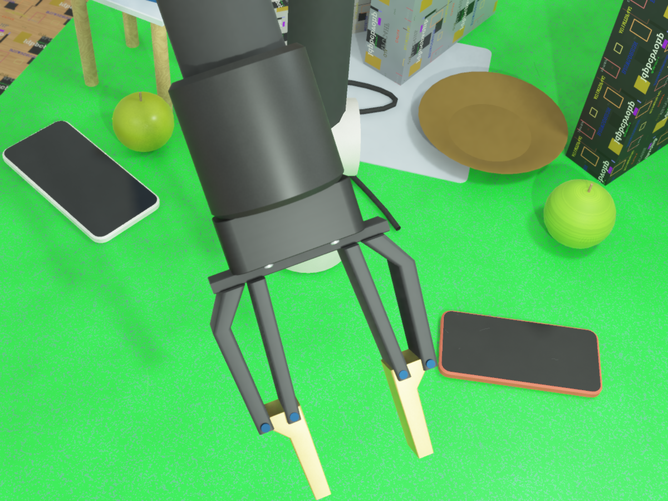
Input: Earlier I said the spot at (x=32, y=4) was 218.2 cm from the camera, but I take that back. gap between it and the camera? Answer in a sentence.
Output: That's 258 cm.
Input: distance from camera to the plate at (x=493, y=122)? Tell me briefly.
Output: 99.6 cm or so.
